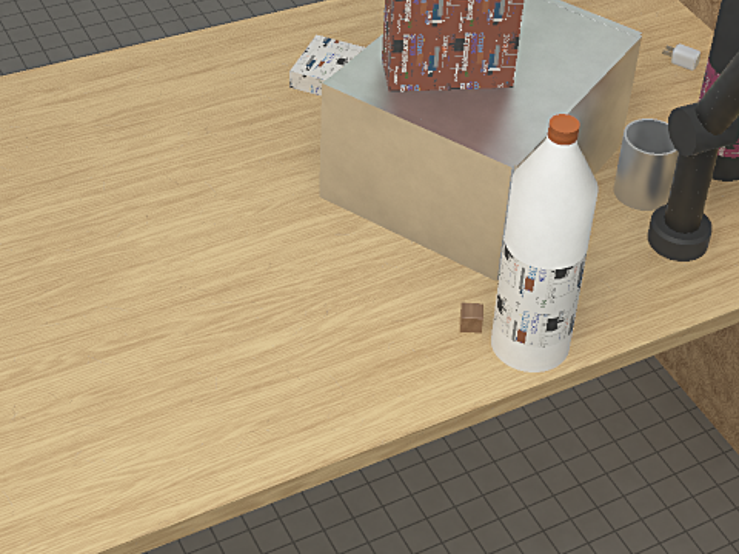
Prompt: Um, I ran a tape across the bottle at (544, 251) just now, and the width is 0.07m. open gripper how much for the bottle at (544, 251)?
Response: 0.07m

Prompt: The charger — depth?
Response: 1.75m.

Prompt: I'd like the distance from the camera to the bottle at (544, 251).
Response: That's 1.28m.

